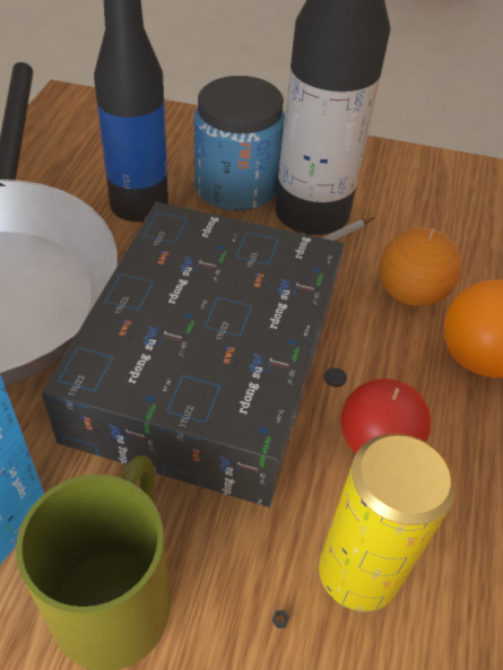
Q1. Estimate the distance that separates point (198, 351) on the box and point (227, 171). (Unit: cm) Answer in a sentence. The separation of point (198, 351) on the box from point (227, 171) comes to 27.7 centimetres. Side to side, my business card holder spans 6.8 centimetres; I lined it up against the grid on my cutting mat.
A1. The straight-line distance between point (198, 351) on the box and point (227, 171) is 27.7 centimetres.

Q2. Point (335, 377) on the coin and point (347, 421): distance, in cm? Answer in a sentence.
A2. The 3D distance between point (335, 377) on the coin and point (347, 421) comes to 8.9 centimetres.

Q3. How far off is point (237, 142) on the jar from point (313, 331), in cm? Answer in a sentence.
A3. As the crow flies, point (237, 142) on the jar to point (313, 331) is 25.7 centimetres.

